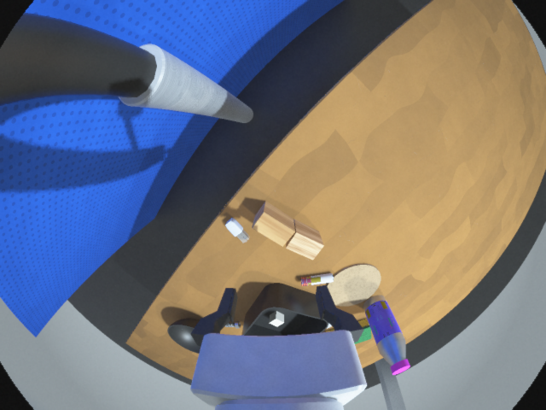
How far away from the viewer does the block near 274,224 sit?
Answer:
221 mm
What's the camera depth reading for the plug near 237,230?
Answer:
253 mm
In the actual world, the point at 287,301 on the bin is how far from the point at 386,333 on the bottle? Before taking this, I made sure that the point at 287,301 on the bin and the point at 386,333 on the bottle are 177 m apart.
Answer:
It looks closer to 177 mm, so I'd double-check that 177 m.
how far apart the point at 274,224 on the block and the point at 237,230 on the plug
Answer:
59 mm
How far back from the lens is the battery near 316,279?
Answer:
280 mm
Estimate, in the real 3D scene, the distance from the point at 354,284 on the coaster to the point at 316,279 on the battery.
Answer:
76 mm
